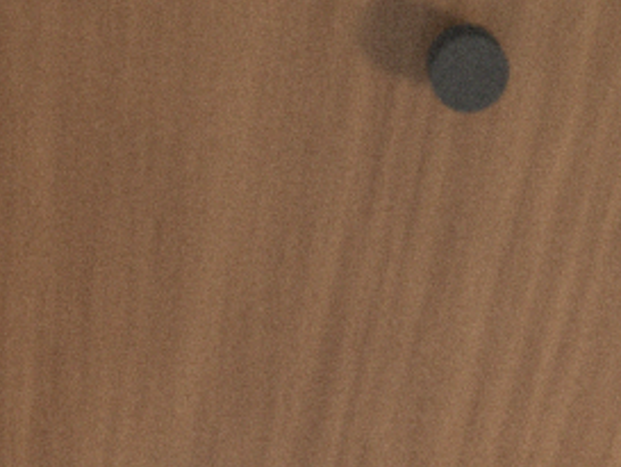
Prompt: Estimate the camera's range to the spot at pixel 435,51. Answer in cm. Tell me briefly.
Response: It's roughly 37.4 cm from the lens.

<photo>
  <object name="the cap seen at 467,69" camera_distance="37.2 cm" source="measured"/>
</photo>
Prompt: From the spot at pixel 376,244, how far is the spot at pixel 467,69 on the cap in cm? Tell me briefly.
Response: It comes to 7.7 cm.

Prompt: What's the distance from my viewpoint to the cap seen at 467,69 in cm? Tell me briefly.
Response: That's 37.2 cm.

